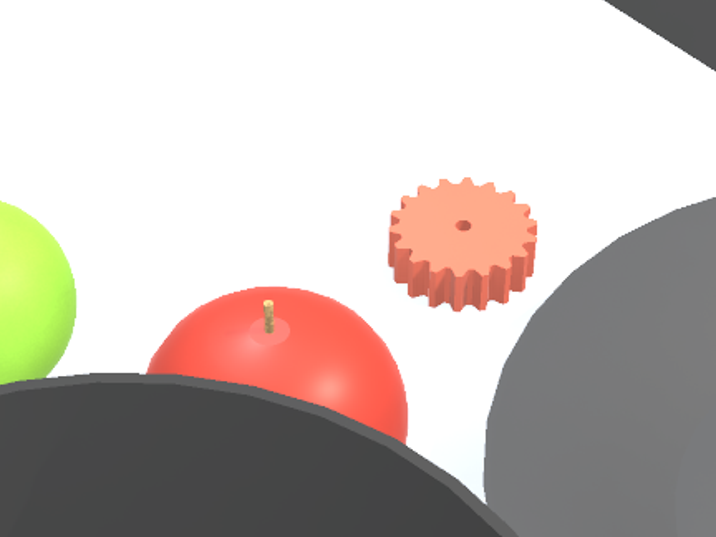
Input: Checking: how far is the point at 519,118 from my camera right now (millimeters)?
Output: About 653 mm
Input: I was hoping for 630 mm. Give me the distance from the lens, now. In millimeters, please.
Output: About 653 mm
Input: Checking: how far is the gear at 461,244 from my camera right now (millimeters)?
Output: About 580 mm
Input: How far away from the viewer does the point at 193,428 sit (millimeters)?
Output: About 407 mm
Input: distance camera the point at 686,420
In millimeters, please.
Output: About 539 mm
